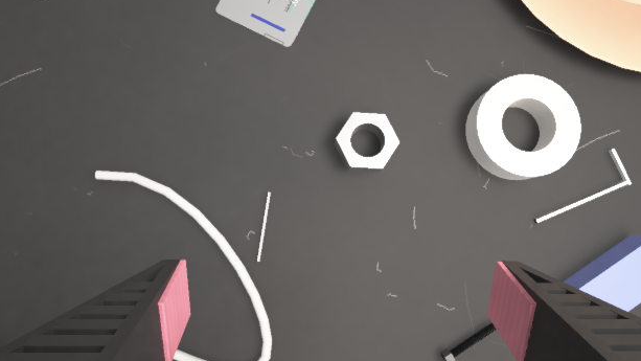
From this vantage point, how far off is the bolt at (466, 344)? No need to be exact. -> Approximately 10 inches
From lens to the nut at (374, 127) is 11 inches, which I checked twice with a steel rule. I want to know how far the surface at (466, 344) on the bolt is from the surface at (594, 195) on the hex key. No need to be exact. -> Approximately 5 inches
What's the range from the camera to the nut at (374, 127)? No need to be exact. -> 11 inches
